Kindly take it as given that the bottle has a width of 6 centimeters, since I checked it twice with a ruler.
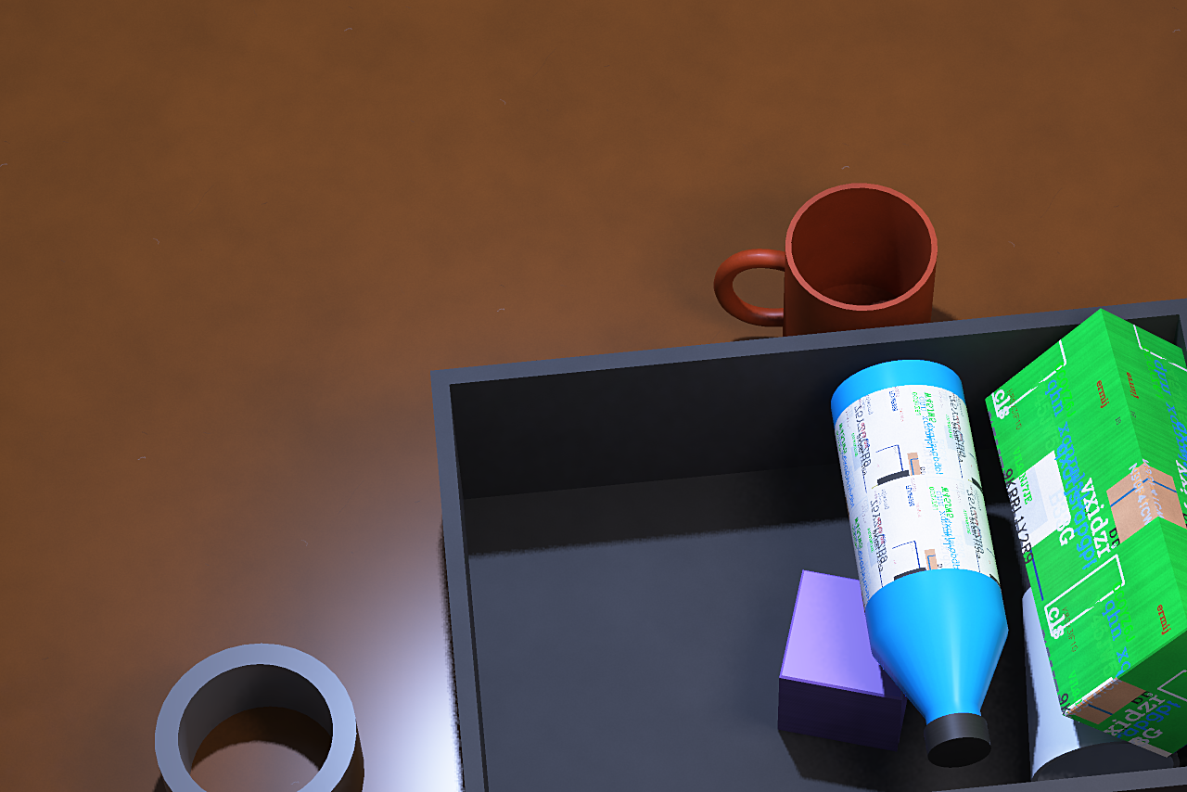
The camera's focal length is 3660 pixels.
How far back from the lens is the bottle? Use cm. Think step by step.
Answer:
Actual span = 6.0 cm (as stated)
Endpoints: (859, 575), (993, 552)
Apparent span = sqrt((993 - 859)**2 + (575 - 552)**2) = 136 px
Distance = focal length * actual span / apparent span = 3660 * 6.0 / 136 = 161.5 cm
